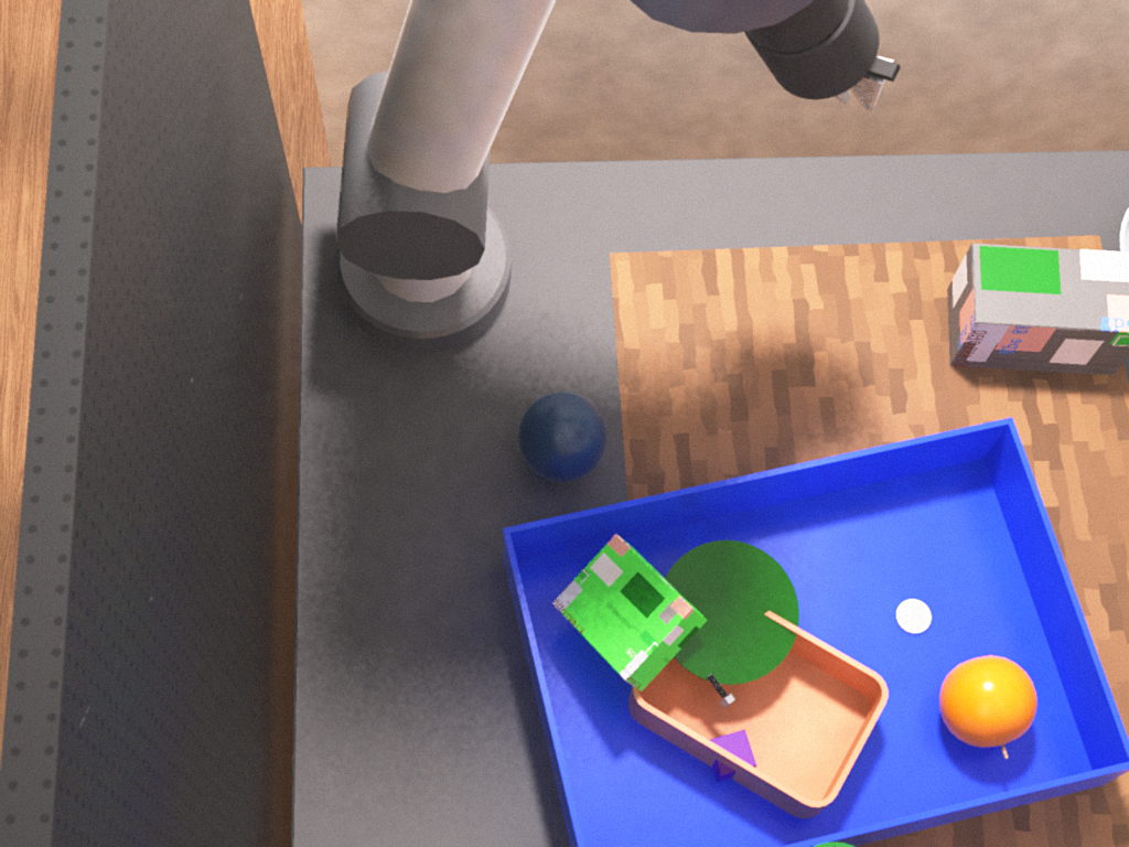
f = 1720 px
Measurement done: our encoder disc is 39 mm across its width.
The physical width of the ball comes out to 65 mm.
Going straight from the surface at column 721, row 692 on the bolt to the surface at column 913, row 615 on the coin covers 171 mm.
